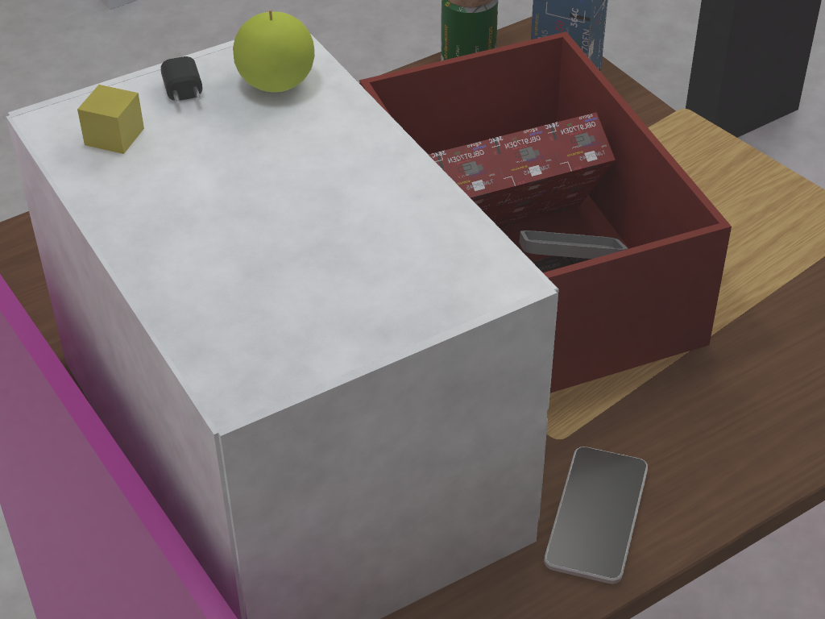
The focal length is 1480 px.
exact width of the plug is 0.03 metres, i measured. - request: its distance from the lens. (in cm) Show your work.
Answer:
Real size: about 3.0 cm (given)
Opposite edges: (164, 83), (199, 76)
Apparent size = sqrt((199 - 164)^2 + (83 - 76)^2) = 36 px
Distance from the camera = focal length * real size / apparent size = 1480 * 3.0 / 36 = 123.3 cm
